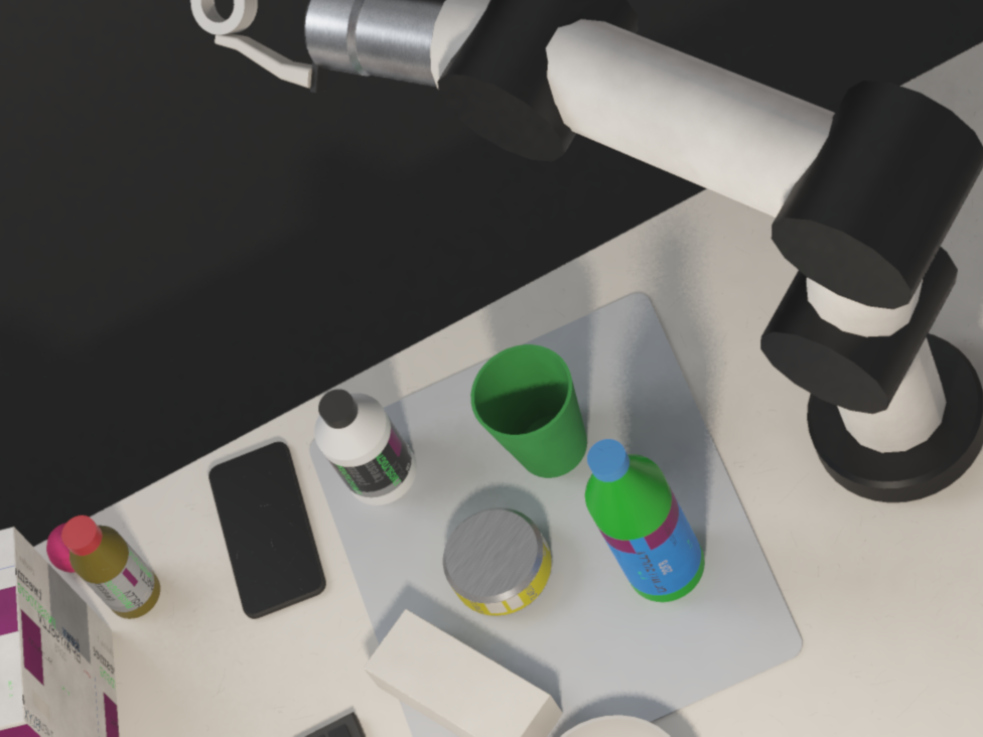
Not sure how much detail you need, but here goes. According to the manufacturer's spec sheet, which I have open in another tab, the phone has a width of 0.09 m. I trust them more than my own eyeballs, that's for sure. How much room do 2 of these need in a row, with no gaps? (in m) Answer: 0.18 m
